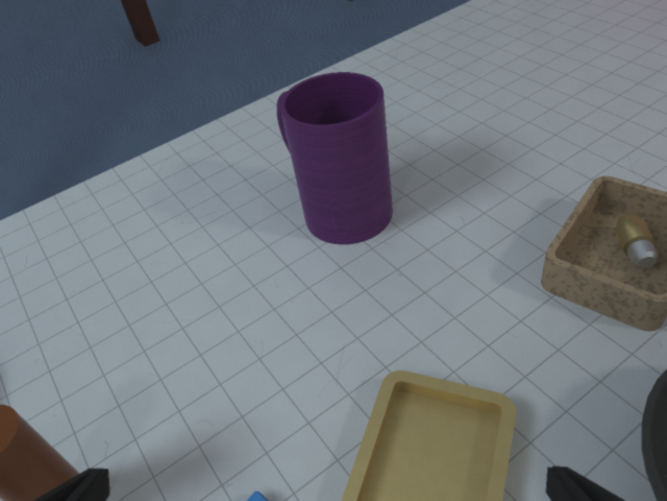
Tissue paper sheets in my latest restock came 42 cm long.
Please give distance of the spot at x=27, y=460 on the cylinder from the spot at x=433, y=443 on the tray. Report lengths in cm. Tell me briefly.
Around 18.5 cm.

